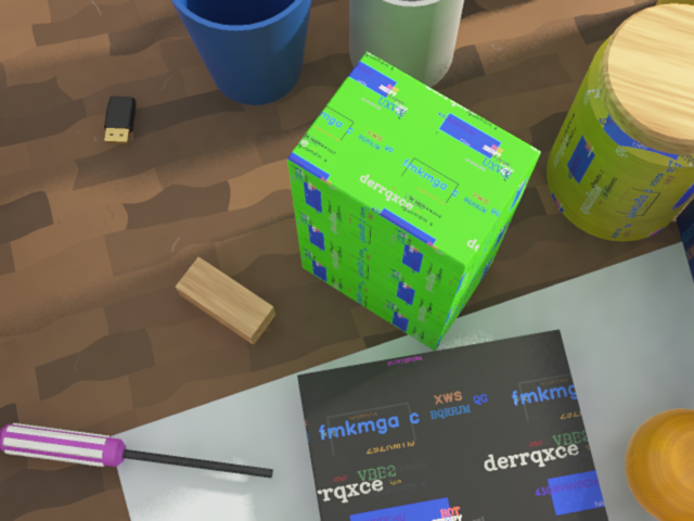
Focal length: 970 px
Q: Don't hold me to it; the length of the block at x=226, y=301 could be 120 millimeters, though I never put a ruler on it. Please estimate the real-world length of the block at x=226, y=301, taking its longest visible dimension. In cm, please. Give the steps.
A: Depth ≈ 56.0 cm
Edge pixels: (185, 273), (265, 327)
Size in the image = √((265 - 185)² + (327 - 273)²) = 97 px
Physical size = depth · size in the image / focal length = 56.0 · 97 / 970 = 5.6 cm
